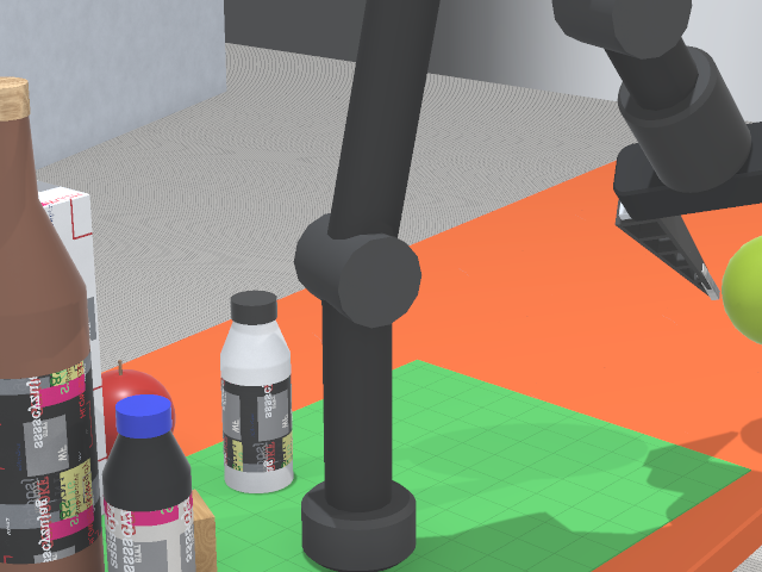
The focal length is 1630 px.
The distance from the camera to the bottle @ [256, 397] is 1045 millimetres.
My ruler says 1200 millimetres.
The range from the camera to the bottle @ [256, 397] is 1200 millimetres.
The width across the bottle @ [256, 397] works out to 51 millimetres.
